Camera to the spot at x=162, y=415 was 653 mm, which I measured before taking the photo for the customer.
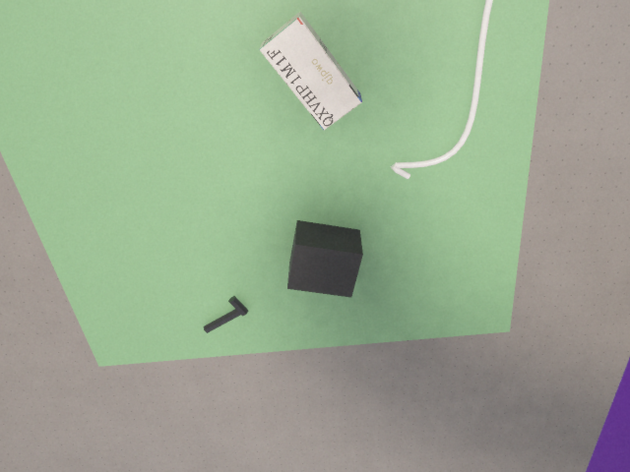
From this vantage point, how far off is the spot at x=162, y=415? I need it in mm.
653

